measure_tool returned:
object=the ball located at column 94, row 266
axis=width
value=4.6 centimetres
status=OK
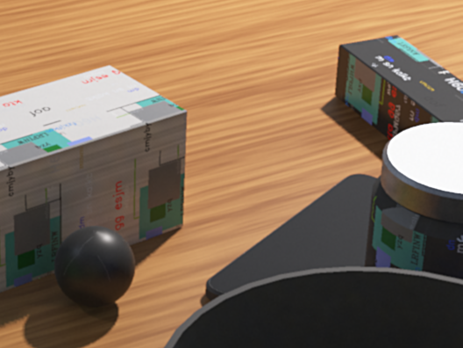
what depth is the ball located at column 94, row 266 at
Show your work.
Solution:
Actual size = 4.6 cm (as stated)
Opposite edges: (54, 266), (134, 266)
Size in the image = 134 - 54 = 80 px
Focal length ~ 1590 px
Distance from the camera = focal length * actual size / size in the image = 1590 * 4.6 / 80 = 91.4 cm
